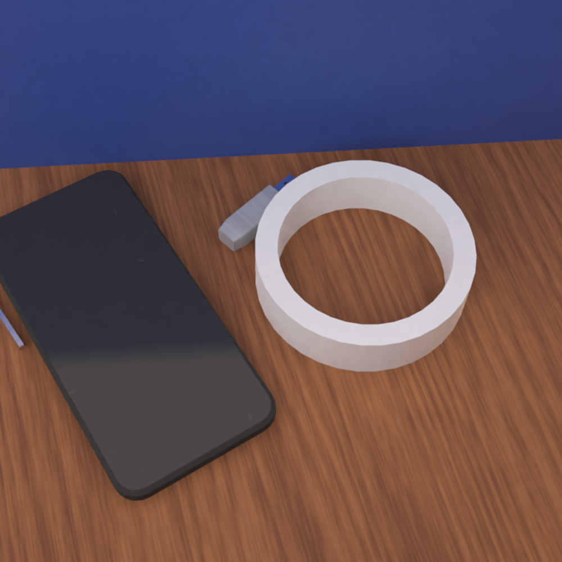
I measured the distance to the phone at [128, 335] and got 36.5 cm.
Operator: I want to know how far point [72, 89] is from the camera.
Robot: approx. 37.7 cm
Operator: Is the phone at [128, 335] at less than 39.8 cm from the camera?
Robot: yes
